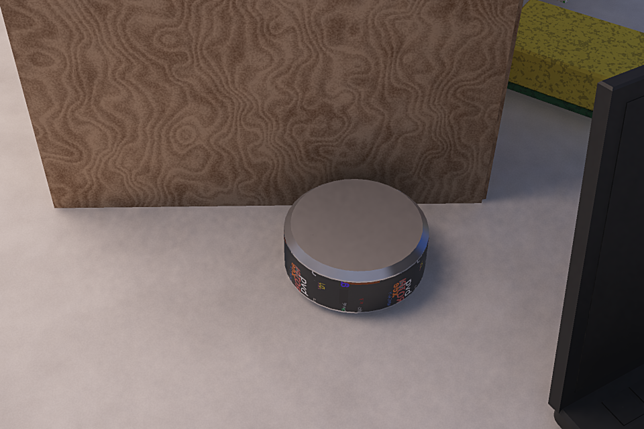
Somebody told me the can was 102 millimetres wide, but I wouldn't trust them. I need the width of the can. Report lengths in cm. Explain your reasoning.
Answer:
Distance ~ 51.0 cm
Edge pixels: (284, 246), (427, 246)
Apparent size = 427 - 284 = 143 px
Focal length ~ 890 px
Actual size = distance * apparent size / focal length = 51.0 * 143 / 890 = 8.2 cm
